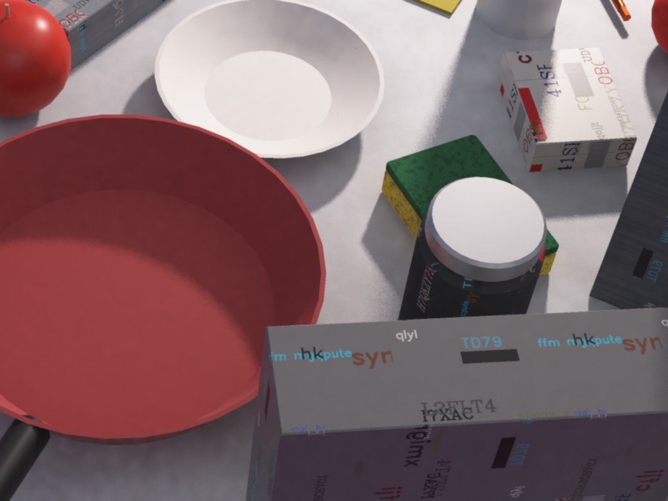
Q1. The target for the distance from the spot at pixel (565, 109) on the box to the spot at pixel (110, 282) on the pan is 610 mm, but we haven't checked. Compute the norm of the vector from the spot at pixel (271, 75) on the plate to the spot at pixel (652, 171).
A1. approx. 299 mm

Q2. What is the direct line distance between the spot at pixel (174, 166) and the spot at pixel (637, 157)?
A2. approx. 317 mm

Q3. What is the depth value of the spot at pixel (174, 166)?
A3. approx. 952 mm

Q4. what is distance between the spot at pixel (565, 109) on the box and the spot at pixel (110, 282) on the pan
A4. approx. 328 mm

